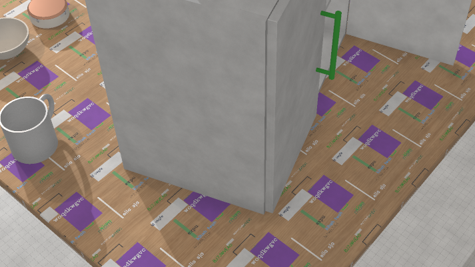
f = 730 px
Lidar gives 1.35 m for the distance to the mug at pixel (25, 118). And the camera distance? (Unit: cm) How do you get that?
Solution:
Distance from the camera = 135.0 cm (from the question)
No estimate is needed, so the answer is 135.0 cm.
